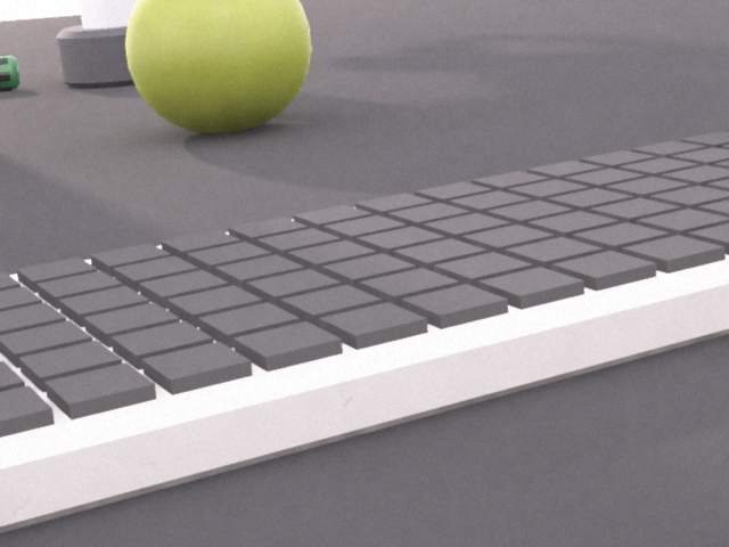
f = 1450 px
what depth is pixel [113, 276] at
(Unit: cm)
~35.5 cm
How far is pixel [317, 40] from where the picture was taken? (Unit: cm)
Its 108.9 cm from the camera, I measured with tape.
108.9 cm
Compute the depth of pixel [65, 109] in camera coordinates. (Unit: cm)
~82.1 cm
